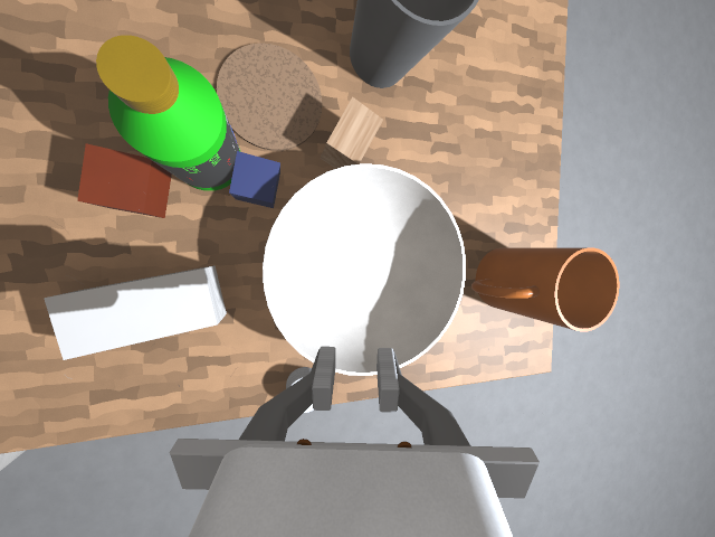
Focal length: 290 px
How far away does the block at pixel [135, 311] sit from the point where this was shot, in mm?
228 mm

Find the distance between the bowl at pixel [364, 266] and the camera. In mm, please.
314 mm

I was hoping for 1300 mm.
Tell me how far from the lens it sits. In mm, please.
314 mm

